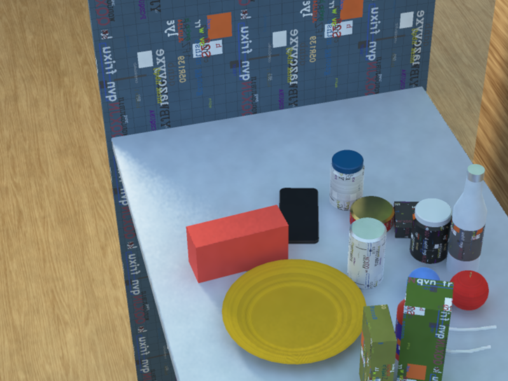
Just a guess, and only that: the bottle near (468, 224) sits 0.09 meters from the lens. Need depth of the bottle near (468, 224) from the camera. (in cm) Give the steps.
Actual span: about 5.9 cm
Opposite edges: (452, 217), (485, 222)
Span in pixels = sqrt((485 - 452)^2 + (222 - 217)^2) = 33 px
Focal length: about 1120 px
Distance = focal length * actual span / span in pixels = 1120 * 5.9 / 33 = 200.2 cm
